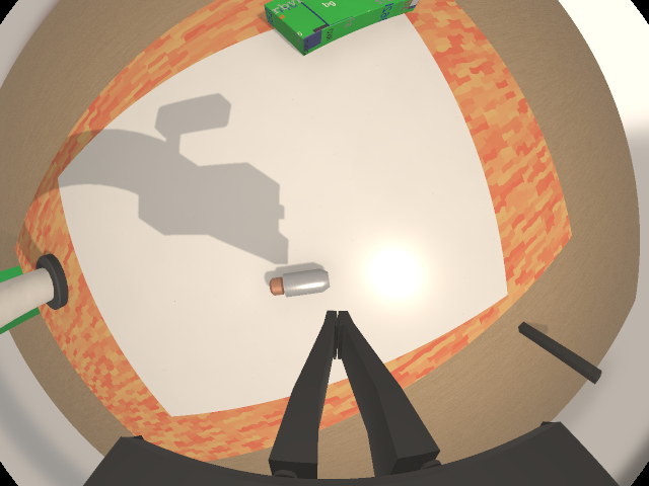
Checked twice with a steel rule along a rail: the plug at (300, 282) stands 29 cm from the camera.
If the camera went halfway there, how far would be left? 14.5 cm
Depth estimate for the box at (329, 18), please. approximately 22.5 cm
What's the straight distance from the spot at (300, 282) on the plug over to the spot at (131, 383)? approximately 45.3 cm
